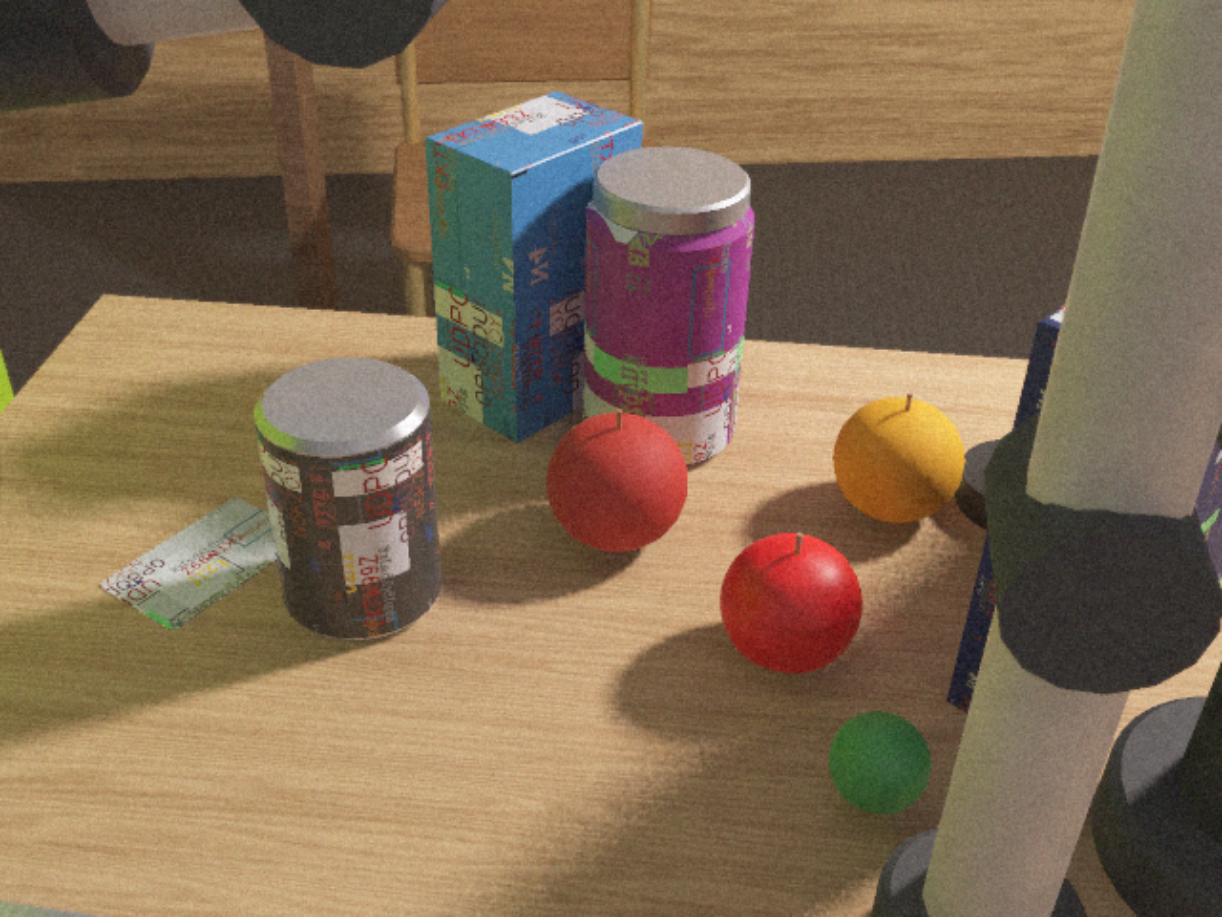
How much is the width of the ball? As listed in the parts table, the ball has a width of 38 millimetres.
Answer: 38 millimetres
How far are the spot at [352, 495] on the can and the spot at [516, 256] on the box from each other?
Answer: roughly 176 millimetres
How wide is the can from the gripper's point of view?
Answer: roughly 70 millimetres
